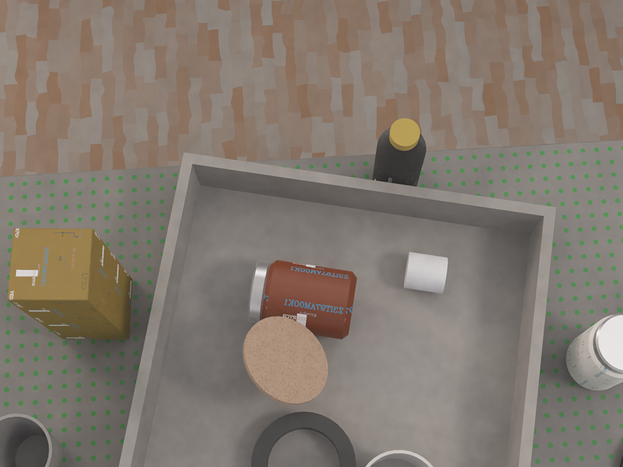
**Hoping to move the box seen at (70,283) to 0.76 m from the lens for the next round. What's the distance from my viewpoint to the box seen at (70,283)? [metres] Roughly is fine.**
0.92

